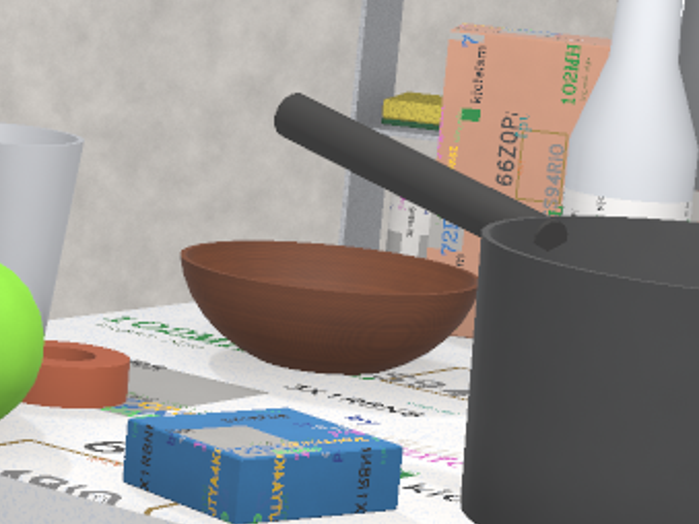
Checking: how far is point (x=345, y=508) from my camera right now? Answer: Approximately 1.33 meters
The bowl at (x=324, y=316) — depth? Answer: Approximately 1.58 meters
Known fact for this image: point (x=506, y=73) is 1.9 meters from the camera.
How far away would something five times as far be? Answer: 9.5 meters
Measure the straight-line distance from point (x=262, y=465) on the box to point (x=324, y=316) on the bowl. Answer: Approximately 0.32 meters
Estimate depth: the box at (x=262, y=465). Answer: Approximately 1.41 meters
